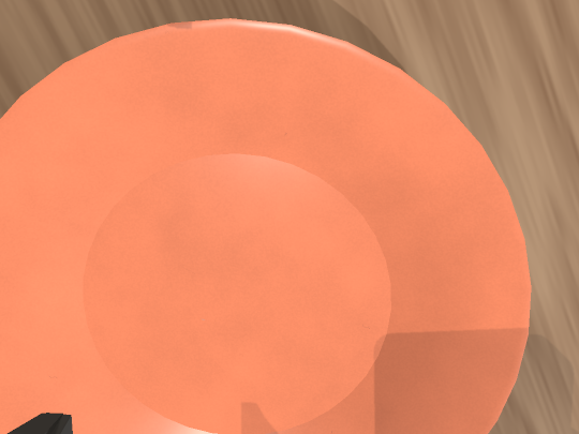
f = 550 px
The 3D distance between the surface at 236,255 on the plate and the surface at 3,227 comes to 79 millimetres.
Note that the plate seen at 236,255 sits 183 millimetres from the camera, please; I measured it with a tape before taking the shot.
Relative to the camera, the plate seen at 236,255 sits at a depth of 183 millimetres.
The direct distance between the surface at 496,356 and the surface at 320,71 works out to 106 millimetres.
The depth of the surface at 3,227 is 169 millimetres.
